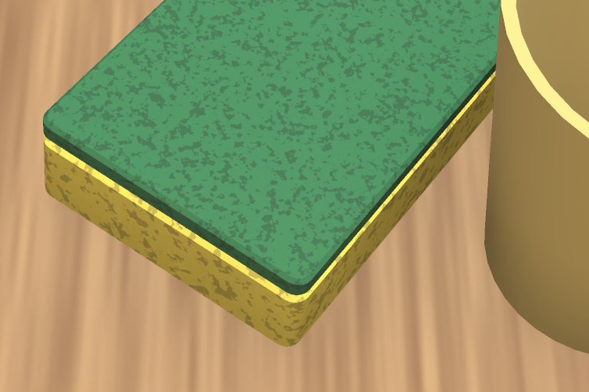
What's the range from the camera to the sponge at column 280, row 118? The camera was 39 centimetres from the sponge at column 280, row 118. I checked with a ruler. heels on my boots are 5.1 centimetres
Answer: 39 centimetres.
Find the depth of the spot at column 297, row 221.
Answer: 37.4 centimetres.
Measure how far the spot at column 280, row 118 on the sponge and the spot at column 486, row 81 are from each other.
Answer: 5.6 centimetres.
